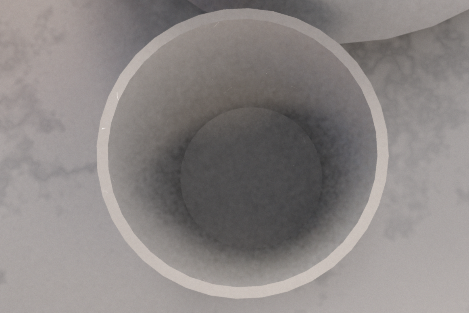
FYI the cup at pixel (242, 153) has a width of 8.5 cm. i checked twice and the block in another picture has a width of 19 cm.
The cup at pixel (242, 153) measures 8.5 cm across.
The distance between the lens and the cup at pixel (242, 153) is 35.7 cm.
